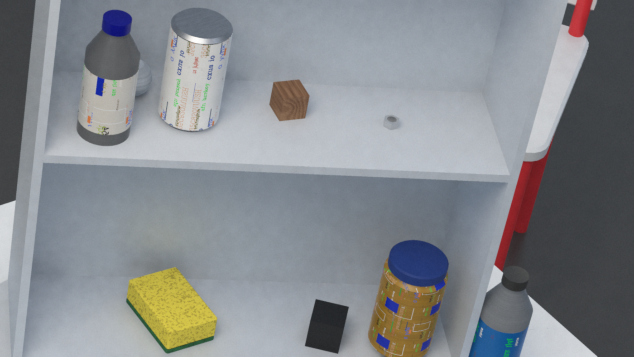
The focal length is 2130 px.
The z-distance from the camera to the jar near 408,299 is 2.4 meters.
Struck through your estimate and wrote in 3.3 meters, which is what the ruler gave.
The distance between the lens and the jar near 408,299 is 3.3 meters.
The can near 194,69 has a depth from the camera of 3 meters.
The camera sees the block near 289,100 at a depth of 3.1 meters.
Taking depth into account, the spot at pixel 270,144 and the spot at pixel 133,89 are 0.2 meters apart.
